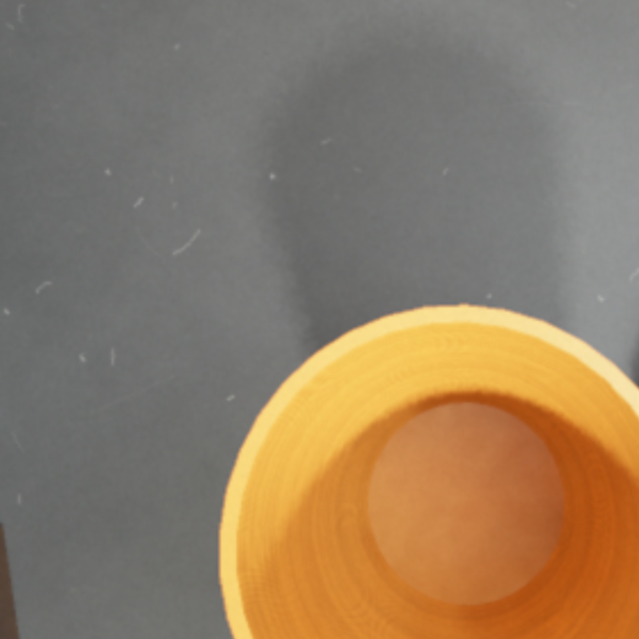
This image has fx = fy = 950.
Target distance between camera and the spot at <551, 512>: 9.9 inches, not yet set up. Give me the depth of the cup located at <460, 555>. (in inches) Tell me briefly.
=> 10.7 inches, roughly.
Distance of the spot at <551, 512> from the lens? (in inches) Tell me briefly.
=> 10.6 inches.
